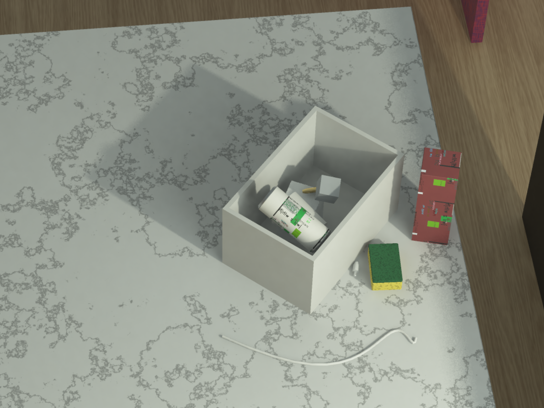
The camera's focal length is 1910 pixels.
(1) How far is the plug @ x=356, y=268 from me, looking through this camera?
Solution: 3.57 m
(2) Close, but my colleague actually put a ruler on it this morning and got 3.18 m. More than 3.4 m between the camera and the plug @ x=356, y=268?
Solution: no
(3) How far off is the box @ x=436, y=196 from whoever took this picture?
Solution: 3.12 m
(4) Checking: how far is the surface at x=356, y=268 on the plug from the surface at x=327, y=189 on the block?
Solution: 0.15 m
